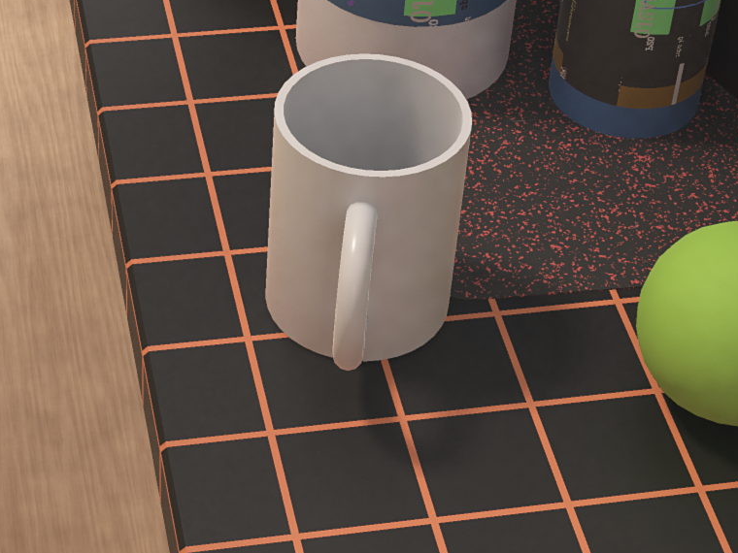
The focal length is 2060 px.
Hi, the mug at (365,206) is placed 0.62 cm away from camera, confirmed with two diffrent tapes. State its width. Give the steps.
0.62 cm can't be right, so I'll go by the picture.
Depth ≈ 68.8 cm
Endpoints: (270, 207), (459, 217)
Apparent size = √((459 - 270)² + (217 - 207)²) = 189 px
Real size = depth × apparent size / focal length = 68.8 × 189 / 2060 = 6.3 cm
